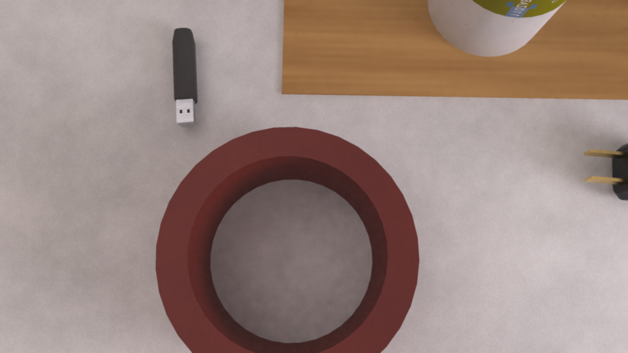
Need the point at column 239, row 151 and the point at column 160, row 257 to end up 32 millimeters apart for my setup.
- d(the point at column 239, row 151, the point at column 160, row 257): 50 millimeters.
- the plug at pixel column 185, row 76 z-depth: 250 millimeters.
